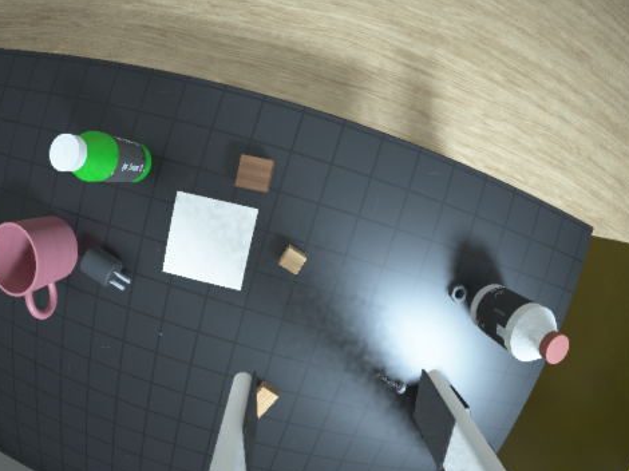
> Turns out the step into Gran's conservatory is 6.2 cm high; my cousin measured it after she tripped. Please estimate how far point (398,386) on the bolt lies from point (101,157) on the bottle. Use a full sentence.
Taking depth into account, point (398,386) on the bolt and point (101,157) on the bottle are 41 cm apart.
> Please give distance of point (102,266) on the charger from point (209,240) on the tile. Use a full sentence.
Between point (102,266) on the charger and point (209,240) on the tile, the distance is 12.5 cm.
